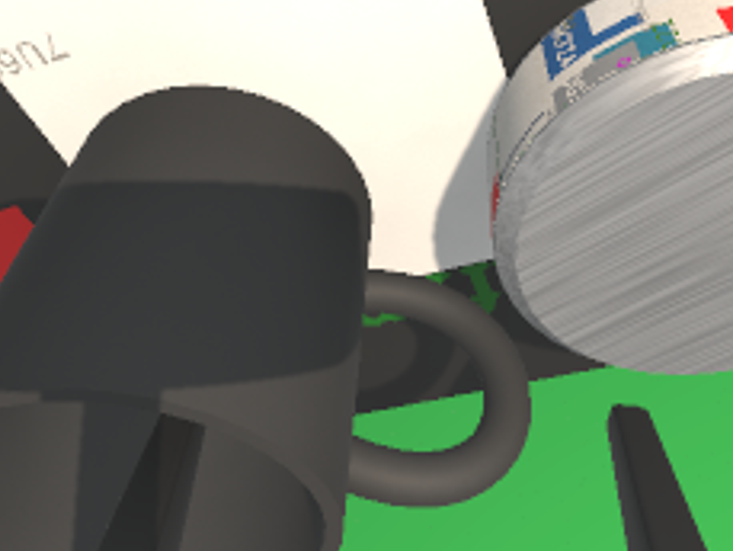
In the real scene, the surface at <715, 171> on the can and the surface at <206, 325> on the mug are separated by 0.09 metres, point to point.
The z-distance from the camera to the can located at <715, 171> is 0.13 metres.
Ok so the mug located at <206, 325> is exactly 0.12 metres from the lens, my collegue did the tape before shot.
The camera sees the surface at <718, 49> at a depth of 0.11 metres.
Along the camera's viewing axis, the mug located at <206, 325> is 0.12 metres out.
